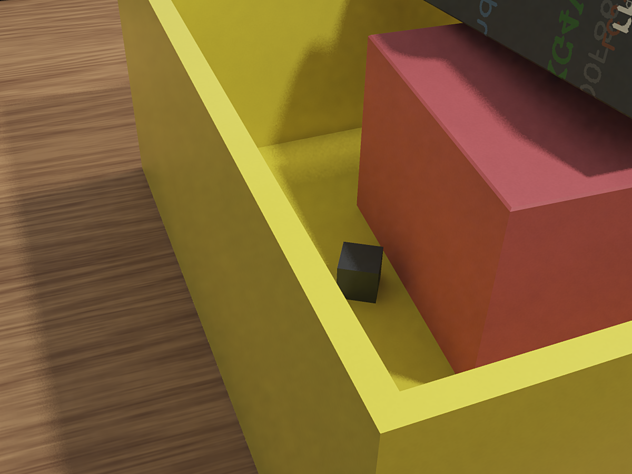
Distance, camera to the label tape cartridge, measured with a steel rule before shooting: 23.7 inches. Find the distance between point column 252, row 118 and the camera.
~15.4 inches
